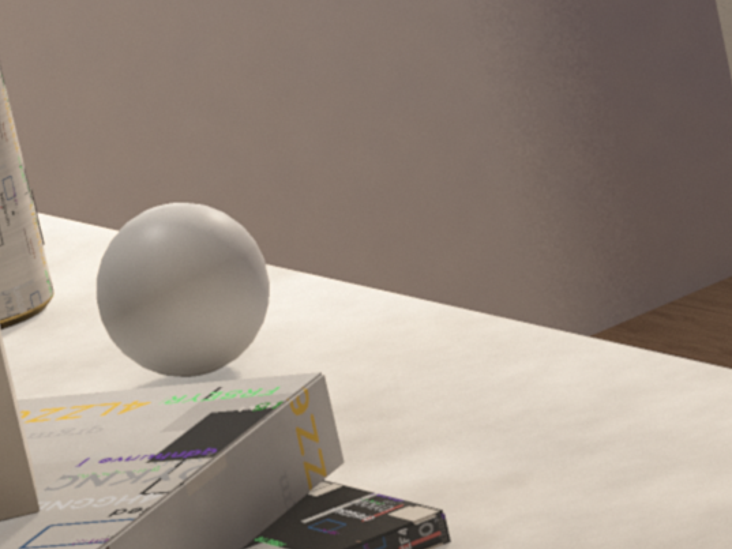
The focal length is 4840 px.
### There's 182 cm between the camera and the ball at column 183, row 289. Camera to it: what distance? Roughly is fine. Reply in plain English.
Depth: 182 cm.

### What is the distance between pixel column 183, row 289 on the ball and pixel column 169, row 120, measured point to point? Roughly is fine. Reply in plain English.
I get 328 cm.

